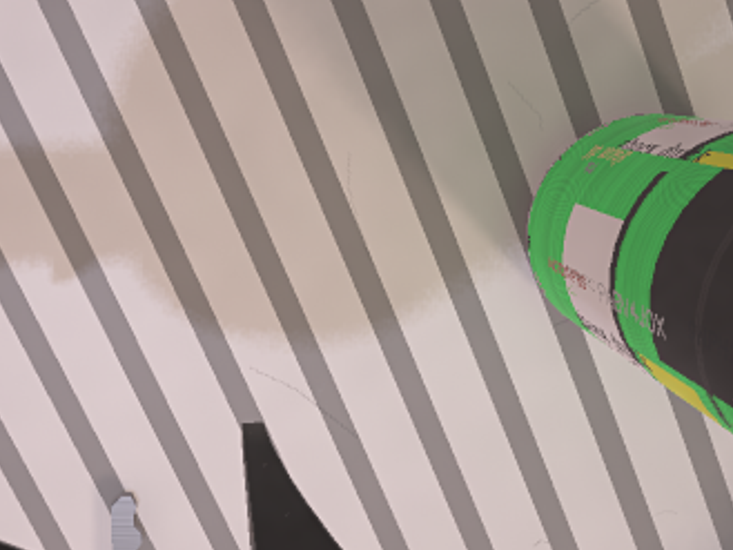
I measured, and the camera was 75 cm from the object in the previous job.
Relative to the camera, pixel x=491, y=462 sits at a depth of 23 cm.
